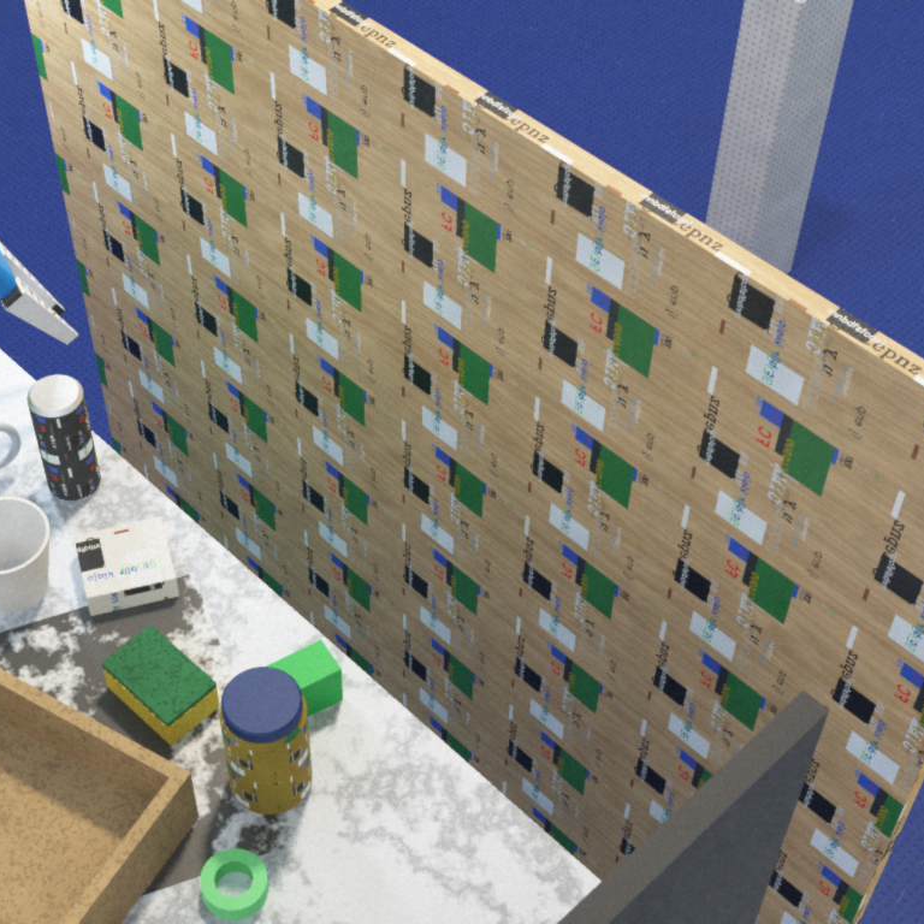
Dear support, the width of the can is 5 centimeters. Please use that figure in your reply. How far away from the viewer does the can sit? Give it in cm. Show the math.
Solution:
True size = 5.0 cm (given)
Edge pixels: (37, 444), (91, 431)
Size in the image = sqrt((91 - 37)**2 + (444 - 431)**2) = 56 px
Focal length ~ 1750 px
Depth = focal length * true size / size in the image = 1750 * 5.0 / 56 = 156.2 cm
